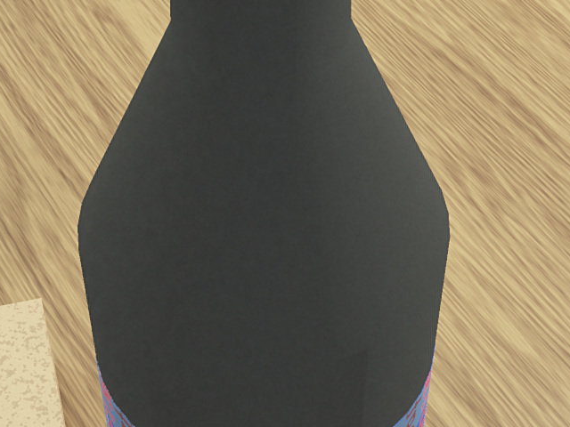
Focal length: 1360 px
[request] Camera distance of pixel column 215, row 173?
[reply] 238 mm
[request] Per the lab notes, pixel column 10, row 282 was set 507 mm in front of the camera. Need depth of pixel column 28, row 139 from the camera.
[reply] 559 mm
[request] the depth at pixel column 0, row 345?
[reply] 444 mm
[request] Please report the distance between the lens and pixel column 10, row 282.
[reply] 507 mm
